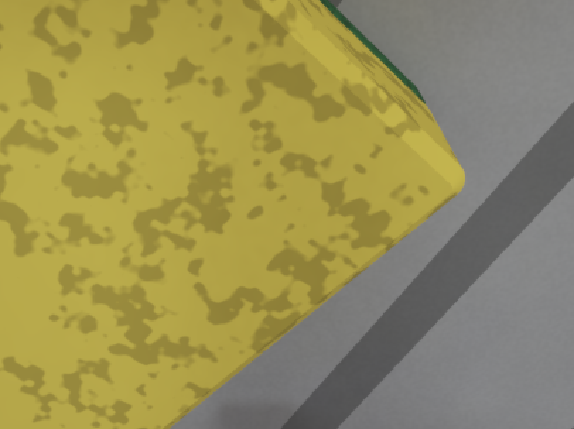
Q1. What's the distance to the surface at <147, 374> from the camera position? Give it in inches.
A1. 4.2

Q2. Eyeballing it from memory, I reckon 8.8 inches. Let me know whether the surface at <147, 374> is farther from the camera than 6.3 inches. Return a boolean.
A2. false

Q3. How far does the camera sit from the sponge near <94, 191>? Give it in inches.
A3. 3.6

